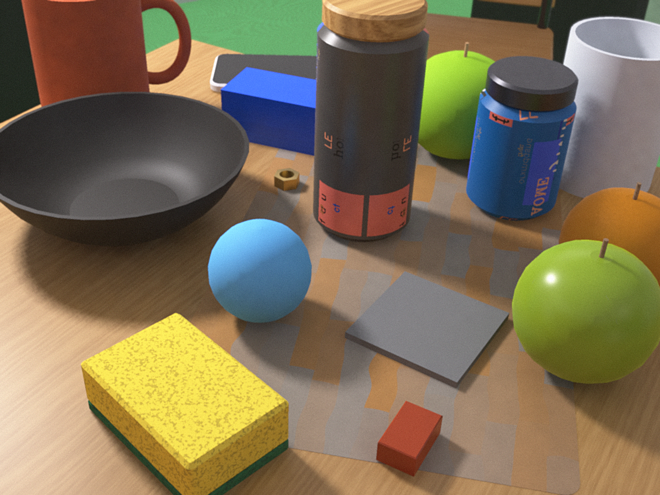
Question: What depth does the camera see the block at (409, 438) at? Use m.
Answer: 0.38 metres

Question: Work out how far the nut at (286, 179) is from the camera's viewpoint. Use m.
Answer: 0.57 metres

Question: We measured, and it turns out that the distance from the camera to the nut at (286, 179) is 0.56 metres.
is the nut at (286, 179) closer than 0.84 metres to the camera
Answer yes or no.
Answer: yes

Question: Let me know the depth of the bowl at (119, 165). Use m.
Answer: 0.57 metres

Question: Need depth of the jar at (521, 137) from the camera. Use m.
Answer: 0.5 metres

